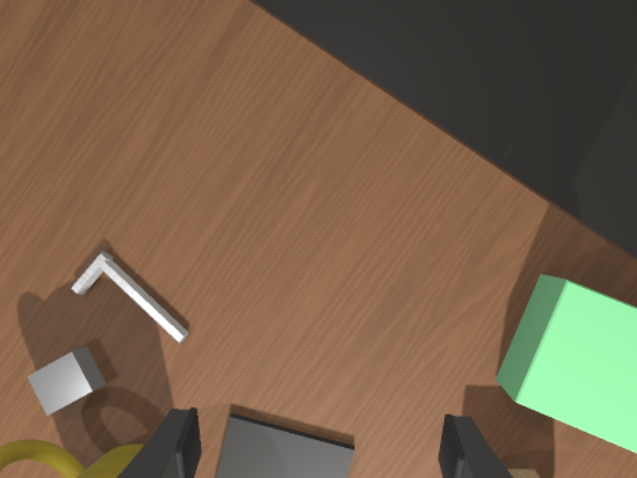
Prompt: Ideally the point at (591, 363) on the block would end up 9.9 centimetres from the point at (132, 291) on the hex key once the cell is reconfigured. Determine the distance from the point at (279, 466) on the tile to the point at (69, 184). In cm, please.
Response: Roughly 20.2 cm in a straight line.

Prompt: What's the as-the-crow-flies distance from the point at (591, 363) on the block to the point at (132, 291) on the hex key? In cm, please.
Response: roughly 23.8 cm

